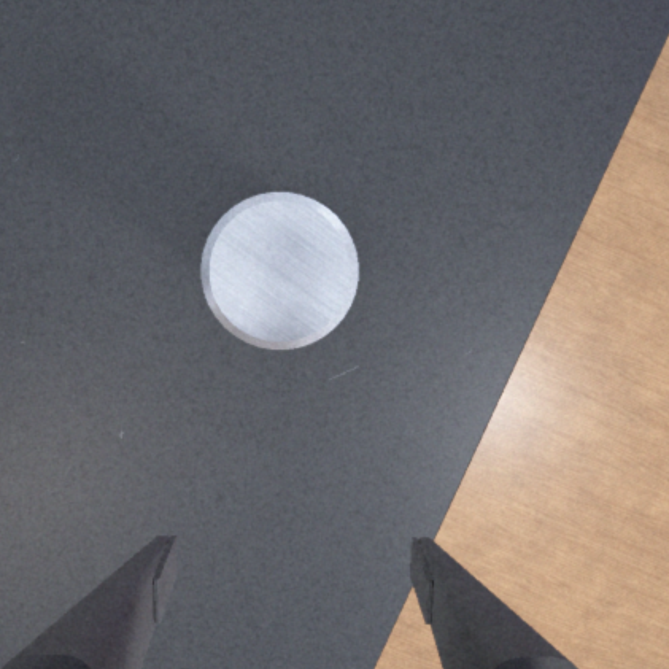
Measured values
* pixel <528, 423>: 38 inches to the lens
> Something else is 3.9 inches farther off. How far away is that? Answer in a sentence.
That comes to 41.9 inches.
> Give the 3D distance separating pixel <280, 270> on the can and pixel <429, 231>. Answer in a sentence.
I get 5.2 inches.
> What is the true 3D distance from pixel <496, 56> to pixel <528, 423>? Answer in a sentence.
It comes to 30.1 inches.
